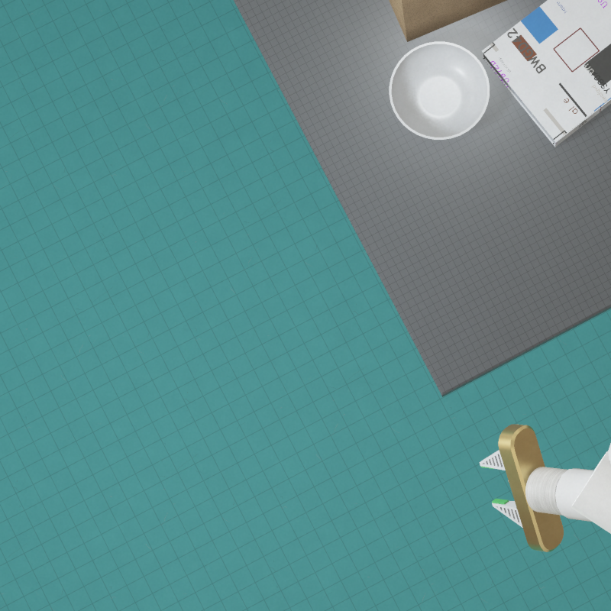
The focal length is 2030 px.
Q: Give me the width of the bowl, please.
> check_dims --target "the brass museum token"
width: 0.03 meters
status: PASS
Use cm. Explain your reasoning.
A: Distance from the camera: about 260.0 cm
Endpoints: (389, 90), (489, 90)
Size in the image = 489 - 389 = 100 px
Physical size = distance from the camera * size in the image / focal length = 260.0 * 100 / 2030 = 12.8 cm
